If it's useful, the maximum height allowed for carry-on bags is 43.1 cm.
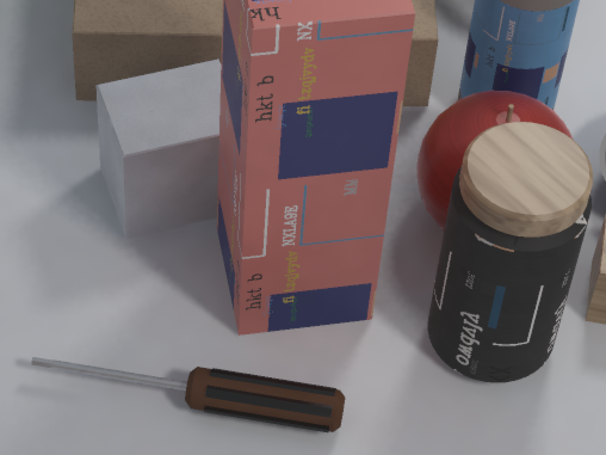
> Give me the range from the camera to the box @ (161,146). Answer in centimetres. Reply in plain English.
91.9 cm from the camera.
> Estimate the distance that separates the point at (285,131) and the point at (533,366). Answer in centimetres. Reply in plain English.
About 18.7 cm.
